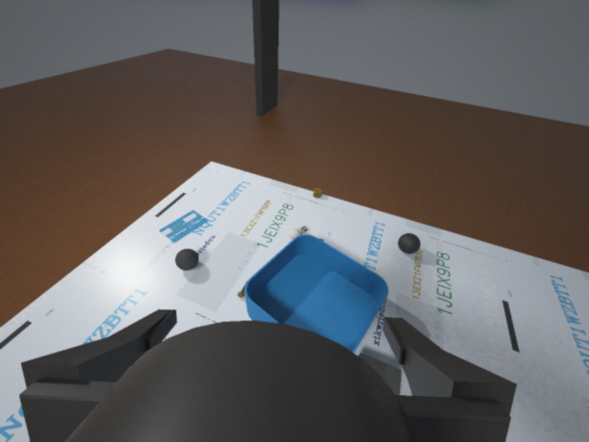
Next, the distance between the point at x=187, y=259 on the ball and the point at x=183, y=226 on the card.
My estimate is 12.7 cm.
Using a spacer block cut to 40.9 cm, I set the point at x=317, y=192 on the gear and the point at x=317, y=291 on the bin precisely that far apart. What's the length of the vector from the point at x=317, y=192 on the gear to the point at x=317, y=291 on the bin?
That's given as 40.9 cm.
